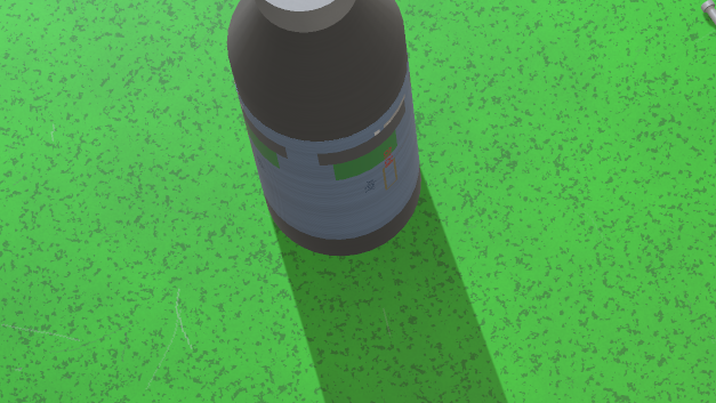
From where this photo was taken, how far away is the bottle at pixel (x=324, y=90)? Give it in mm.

725

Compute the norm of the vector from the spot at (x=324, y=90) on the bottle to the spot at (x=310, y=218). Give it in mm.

89

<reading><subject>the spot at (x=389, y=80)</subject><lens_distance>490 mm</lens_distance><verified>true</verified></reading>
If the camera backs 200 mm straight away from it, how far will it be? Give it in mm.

690

